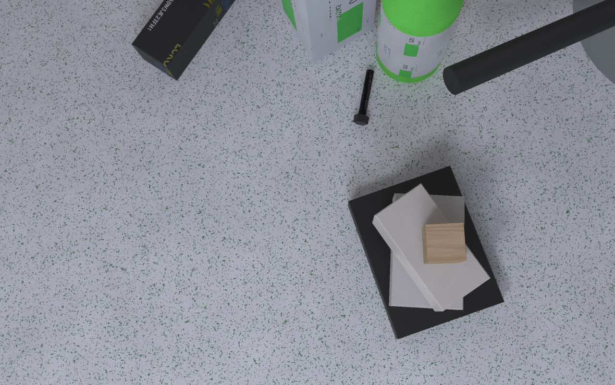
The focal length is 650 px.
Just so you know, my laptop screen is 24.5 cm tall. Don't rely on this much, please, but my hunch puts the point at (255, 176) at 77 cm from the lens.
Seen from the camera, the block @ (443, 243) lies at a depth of 45.9 cm.
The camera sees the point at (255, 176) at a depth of 61.1 cm.
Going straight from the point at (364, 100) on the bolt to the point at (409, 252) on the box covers 18.1 cm.
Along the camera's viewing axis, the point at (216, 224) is 60.4 cm out.
